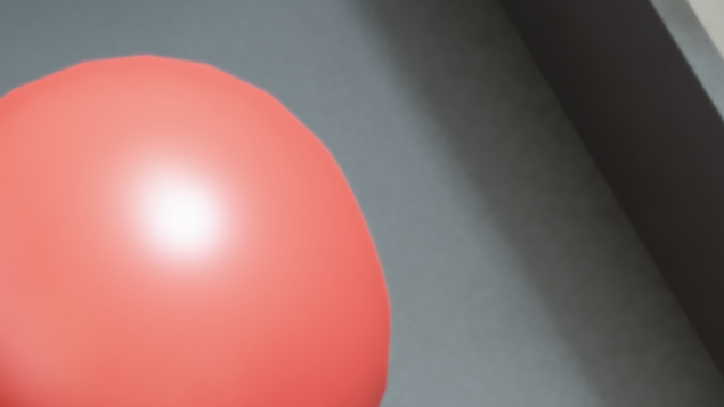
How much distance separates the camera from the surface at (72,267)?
about 98.8 centimeters
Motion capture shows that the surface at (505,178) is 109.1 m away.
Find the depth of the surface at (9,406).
about 99.4 centimeters
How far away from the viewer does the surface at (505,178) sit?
I think there's been a mix-up: it looks like 109.1 centimeters, not 109.1 m.
